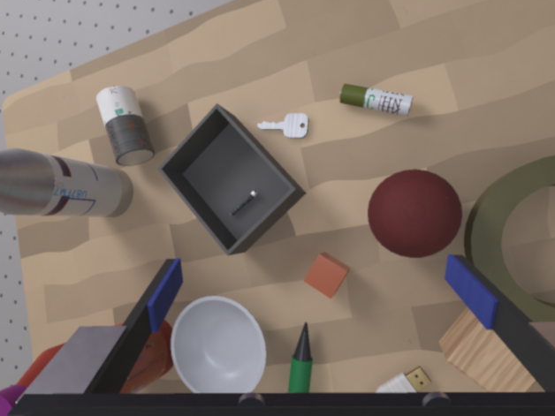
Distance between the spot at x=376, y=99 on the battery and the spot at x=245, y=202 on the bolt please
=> Roughly 125 mm.
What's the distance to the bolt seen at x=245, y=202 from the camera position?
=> 294 mm.
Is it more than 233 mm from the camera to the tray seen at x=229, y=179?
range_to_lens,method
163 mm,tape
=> no
